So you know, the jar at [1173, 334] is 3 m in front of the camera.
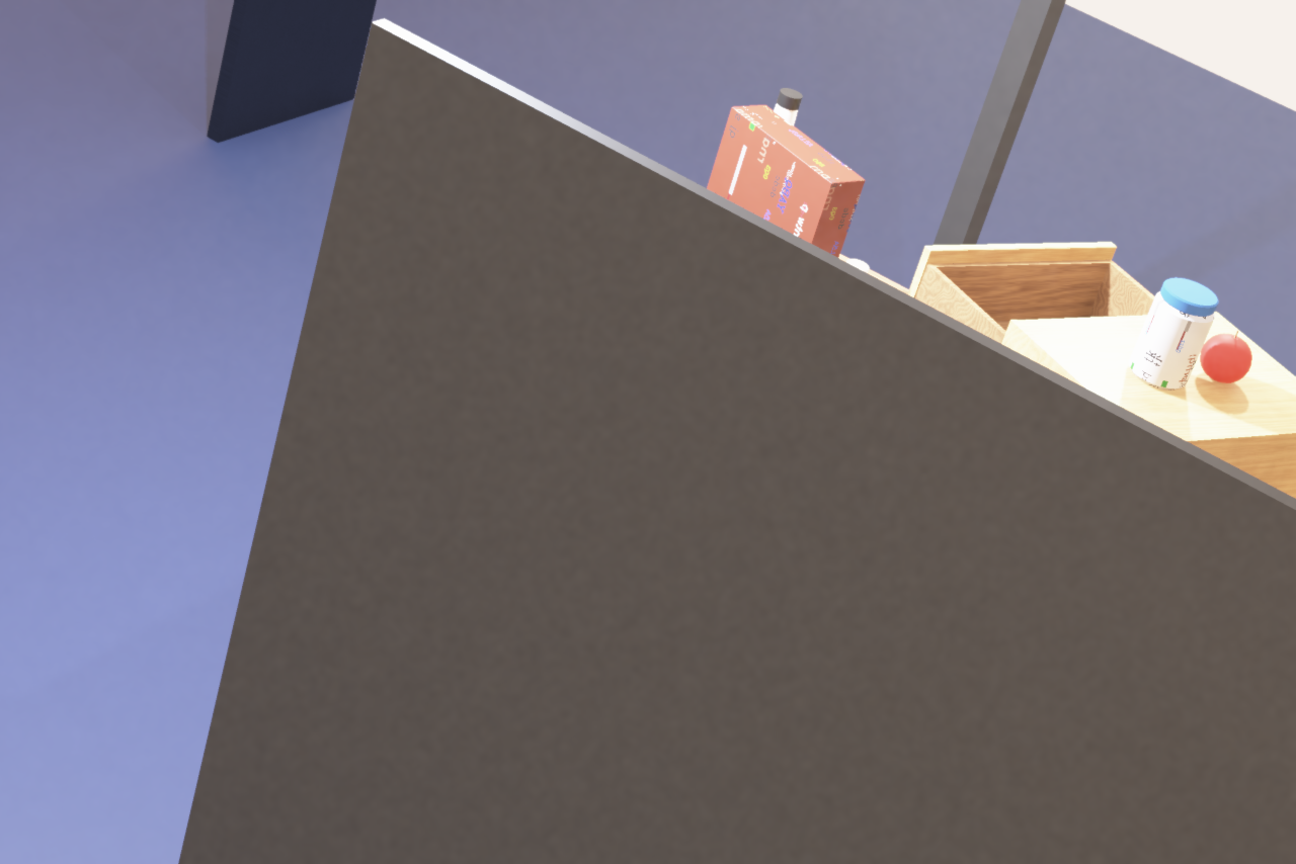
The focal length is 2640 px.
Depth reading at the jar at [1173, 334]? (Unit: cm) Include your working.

Depth: about 300.0 cm (your figure)
No estimate is needed, so the answer is 300.0 cm.
